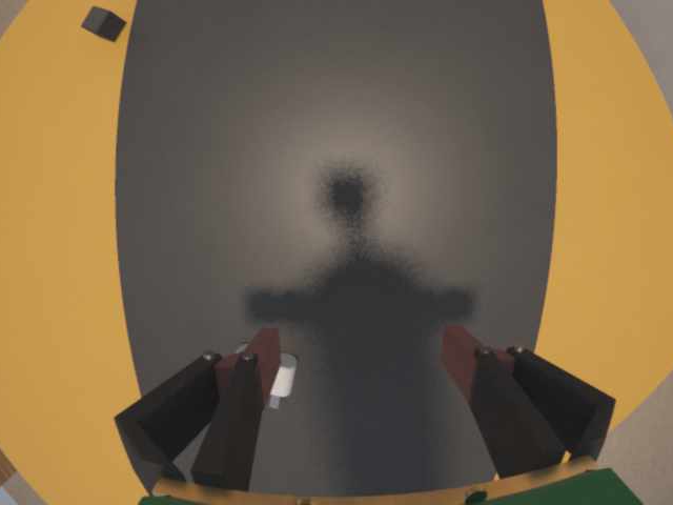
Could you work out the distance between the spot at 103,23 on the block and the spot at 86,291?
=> ~215 mm
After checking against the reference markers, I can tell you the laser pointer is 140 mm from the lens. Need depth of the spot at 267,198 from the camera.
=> ~210 mm
